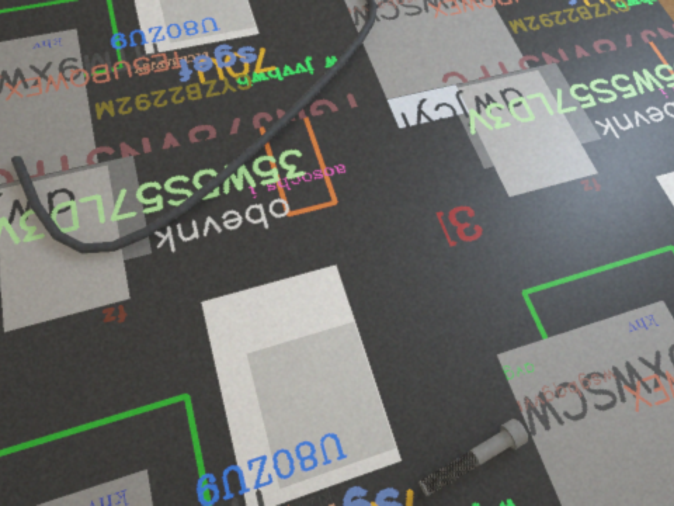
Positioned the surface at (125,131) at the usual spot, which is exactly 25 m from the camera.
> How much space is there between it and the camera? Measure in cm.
It looks closer to 25.2cm, so I'd double-check that 25 m.
